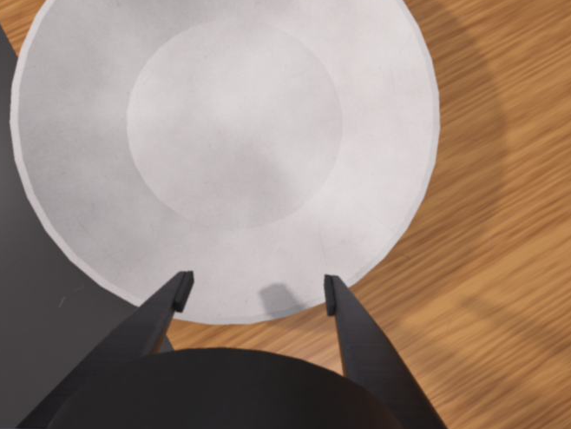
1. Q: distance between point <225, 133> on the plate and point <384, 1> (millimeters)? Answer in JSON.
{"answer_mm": 96}
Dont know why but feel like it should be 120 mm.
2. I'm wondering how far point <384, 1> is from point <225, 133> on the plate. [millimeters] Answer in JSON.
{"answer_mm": 96}
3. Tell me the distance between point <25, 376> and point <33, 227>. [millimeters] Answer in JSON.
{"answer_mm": 69}
